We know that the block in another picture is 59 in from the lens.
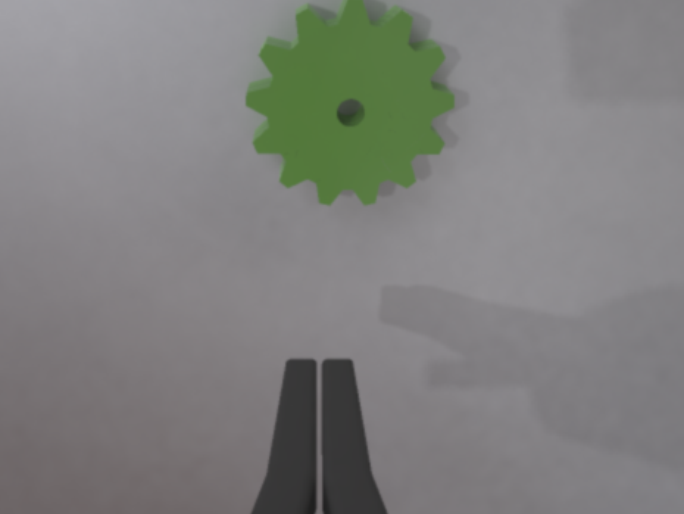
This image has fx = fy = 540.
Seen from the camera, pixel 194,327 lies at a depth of 7 in.
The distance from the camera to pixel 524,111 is 6 in.
